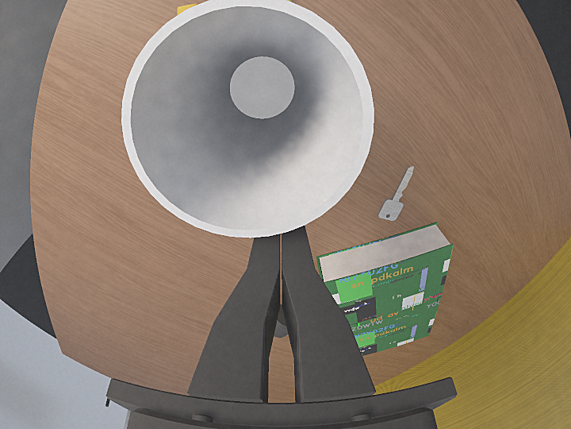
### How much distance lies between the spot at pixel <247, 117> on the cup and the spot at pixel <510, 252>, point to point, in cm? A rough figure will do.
37 cm.

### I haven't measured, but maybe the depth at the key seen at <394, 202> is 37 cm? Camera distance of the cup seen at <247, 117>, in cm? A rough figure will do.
16 cm.

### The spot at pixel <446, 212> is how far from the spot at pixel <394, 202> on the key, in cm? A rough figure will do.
6 cm.

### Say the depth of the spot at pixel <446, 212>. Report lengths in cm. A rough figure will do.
21 cm.

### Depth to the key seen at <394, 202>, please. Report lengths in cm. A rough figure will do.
20 cm.

